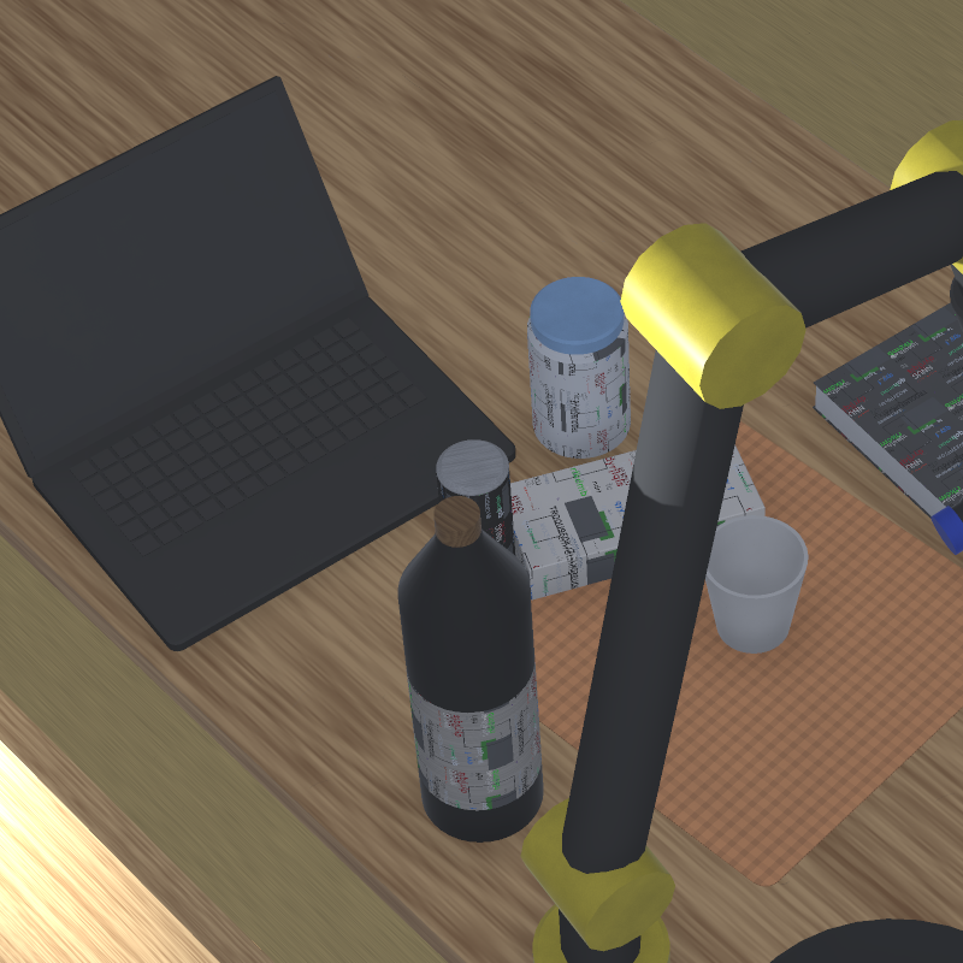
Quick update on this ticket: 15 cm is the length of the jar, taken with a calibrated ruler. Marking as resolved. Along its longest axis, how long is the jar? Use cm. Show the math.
Actual size = 15.0 cm (as stated)
There's nothing to calculate: the length is 15.0 cm.
